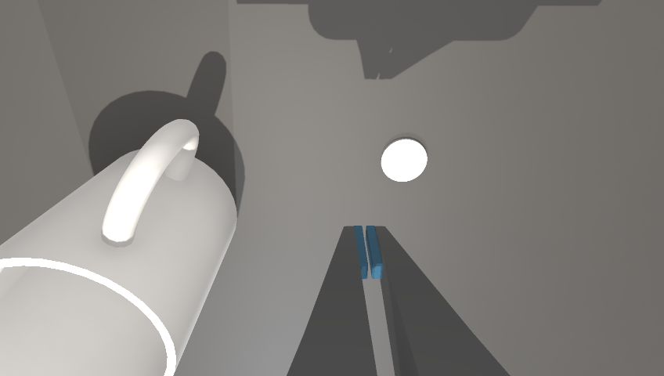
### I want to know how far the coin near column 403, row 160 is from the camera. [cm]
Roughly 19.1 centimeters

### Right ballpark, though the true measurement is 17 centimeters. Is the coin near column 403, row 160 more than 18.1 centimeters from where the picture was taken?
No

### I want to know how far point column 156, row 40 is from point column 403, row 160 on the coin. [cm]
Roughly 11.7 centimeters

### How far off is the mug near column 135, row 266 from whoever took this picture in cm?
Roughly 10.9 centimeters

